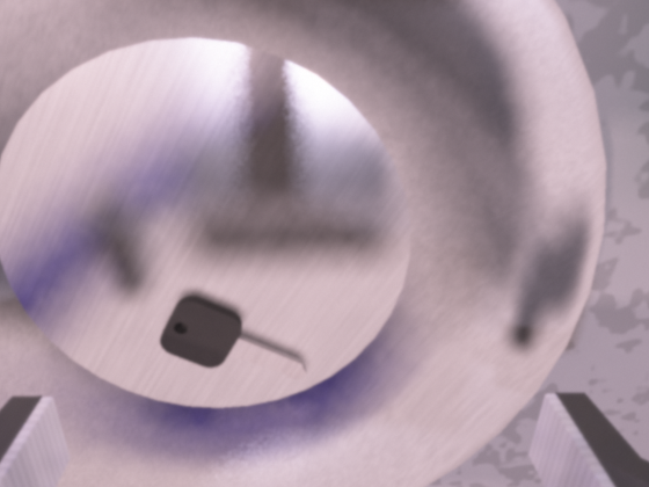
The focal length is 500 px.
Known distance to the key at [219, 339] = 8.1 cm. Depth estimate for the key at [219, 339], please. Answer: 8.1 cm
